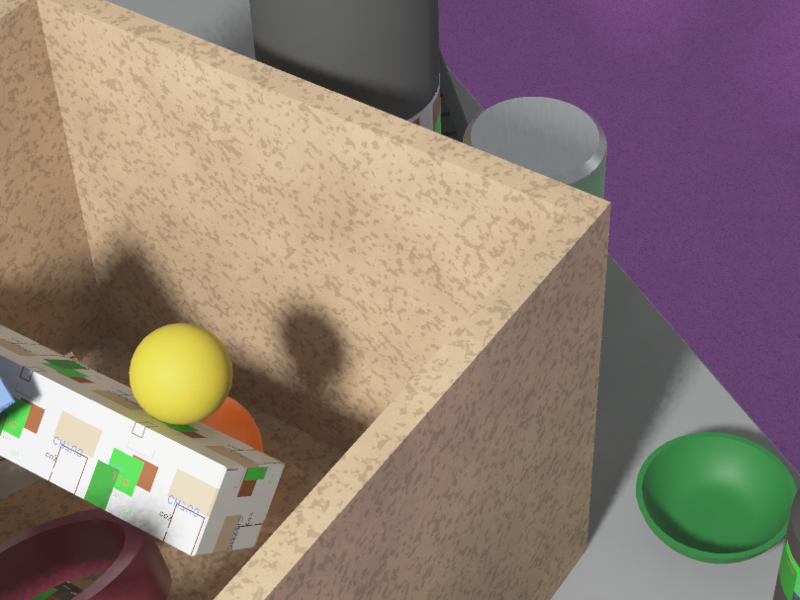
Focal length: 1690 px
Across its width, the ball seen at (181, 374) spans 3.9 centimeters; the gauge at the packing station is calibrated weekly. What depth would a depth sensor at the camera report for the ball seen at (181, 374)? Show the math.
Actual size = 3.9 cm (from the question)
Endpoints: (145, 409), (217, 337)
Size in the image = √((217 − 145)² + (409 − 337)²) = 102 px
Distance = focal length × actual size / size in the image = 1690 × 3.9 / 102 = 64.6 cm
